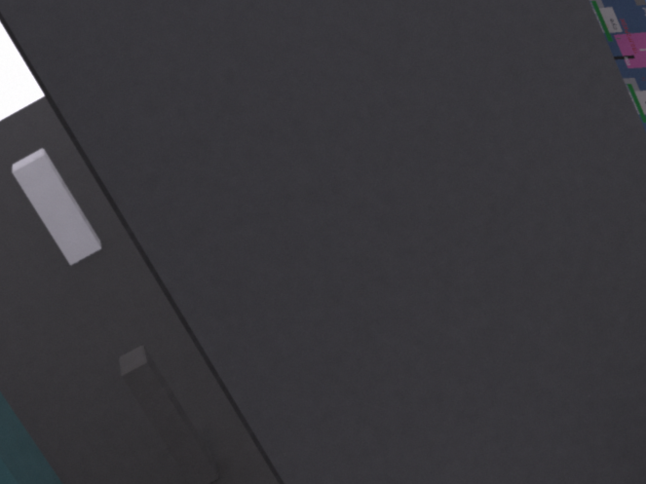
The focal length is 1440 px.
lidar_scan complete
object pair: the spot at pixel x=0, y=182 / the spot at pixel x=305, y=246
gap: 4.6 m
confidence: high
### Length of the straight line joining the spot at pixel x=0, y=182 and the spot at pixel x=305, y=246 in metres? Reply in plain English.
Straight line: 4.6 m.

